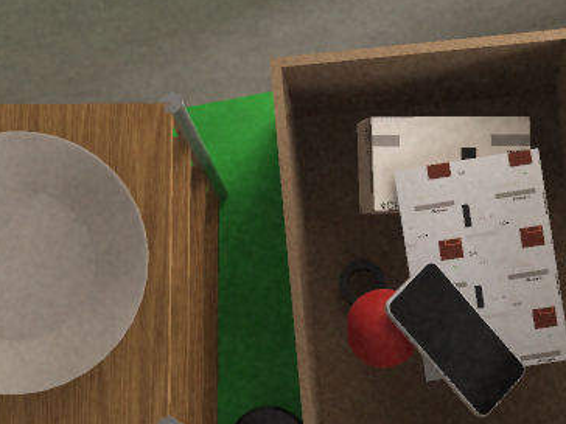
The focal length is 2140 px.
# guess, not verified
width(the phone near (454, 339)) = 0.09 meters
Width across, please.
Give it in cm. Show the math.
Depth ~ 206.0 cm
Edges: (429, 361), (481, 316)
Span in the image = sqrt((481 - 429)**2 + (361 - 316)**2) = 69 px
Real span = depth * span in the image / focal length = 206.0 * 69 / 2140 = 6.6 cm
